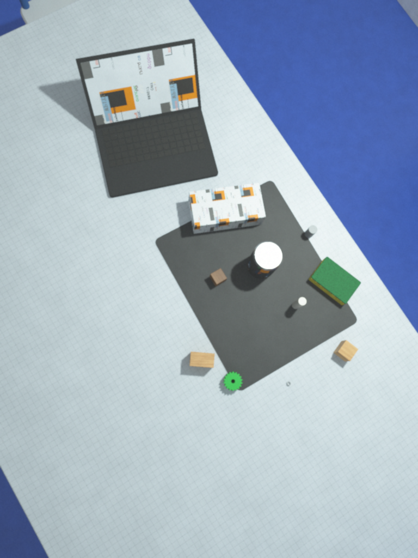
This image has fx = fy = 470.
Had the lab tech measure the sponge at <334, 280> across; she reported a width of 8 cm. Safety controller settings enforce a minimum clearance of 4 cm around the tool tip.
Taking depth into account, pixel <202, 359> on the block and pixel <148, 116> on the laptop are 68 cm apart.
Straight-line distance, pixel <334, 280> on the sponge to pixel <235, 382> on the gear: 37 cm.
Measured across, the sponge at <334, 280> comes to 8 cm.
